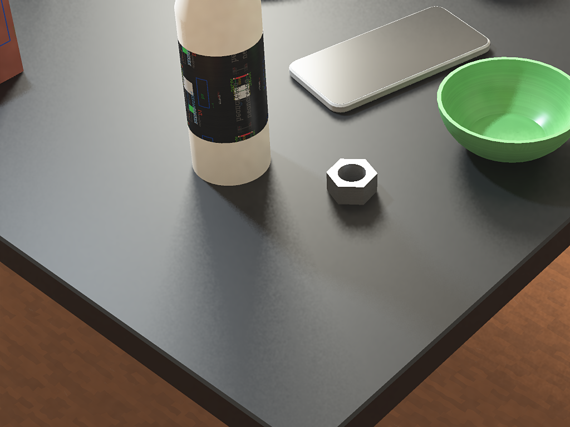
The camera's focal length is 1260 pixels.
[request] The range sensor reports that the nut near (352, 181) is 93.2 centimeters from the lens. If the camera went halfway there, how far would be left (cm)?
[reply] 46.6 centimeters
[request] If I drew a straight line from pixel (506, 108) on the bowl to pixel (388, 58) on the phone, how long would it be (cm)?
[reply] Roughly 11.4 centimeters
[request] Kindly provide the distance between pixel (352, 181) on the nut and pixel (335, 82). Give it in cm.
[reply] Roughly 11.7 centimeters
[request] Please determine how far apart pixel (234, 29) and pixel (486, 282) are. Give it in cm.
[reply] Roughly 24.1 centimeters
